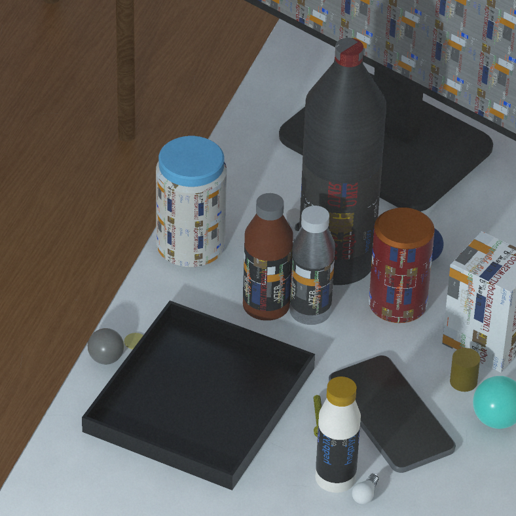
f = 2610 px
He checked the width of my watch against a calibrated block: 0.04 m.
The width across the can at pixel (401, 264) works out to 0.06 m.
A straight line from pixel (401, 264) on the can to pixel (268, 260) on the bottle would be 0.15 m long.
